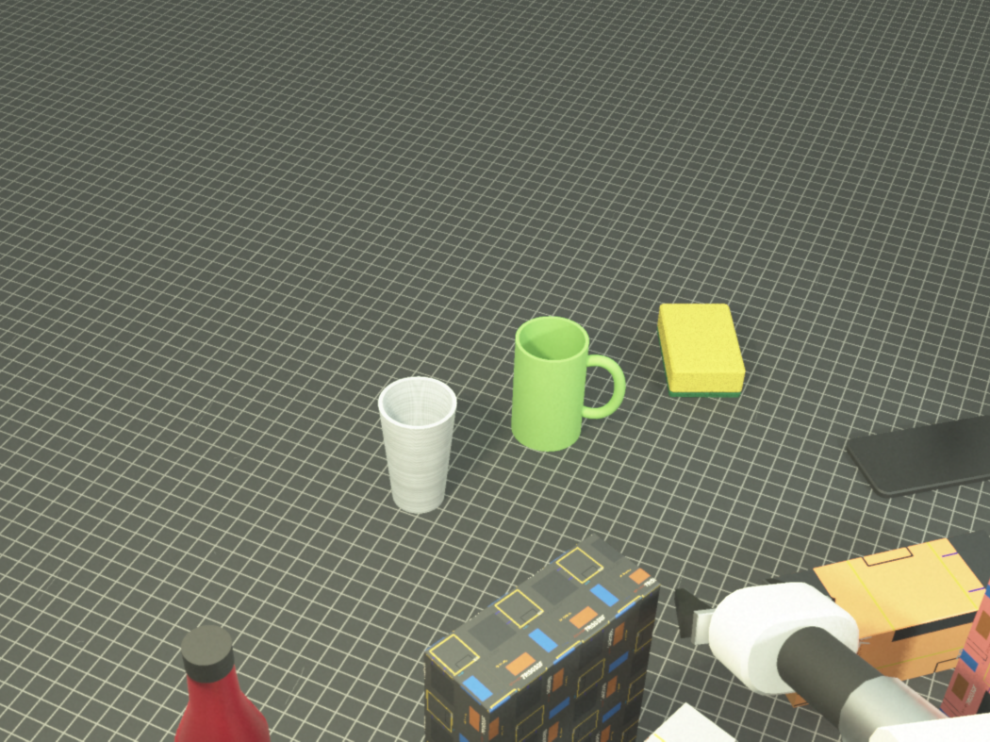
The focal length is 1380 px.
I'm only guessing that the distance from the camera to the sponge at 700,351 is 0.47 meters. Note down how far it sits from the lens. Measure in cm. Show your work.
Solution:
Actual size ≈ 7.5 cm
Opposite edges: (661, 350), (739, 350)
Size in the image = 739 − 661 = 78 px
Distance = focal length × actual size / size in the image = 1380 × 7.5 / 78 = 132.7 cm
